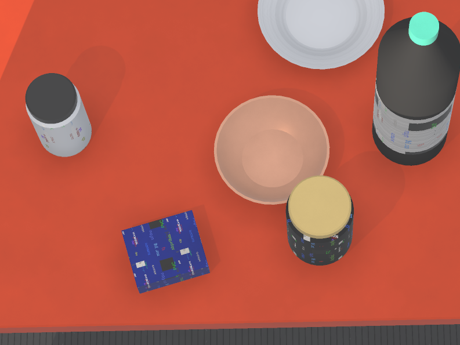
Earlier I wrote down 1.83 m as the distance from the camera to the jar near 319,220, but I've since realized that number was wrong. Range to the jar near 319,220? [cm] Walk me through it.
Actual span ≈ 7.2 cm
Opposite edges: (286, 220), (352, 220)
Span in pixels = 352 - 286 = 66 px
Focal length ≈ 1740 px
Distance = focal length · actual span / span in pixels = 1740 · 7.2 / 66 = 189.8 cm
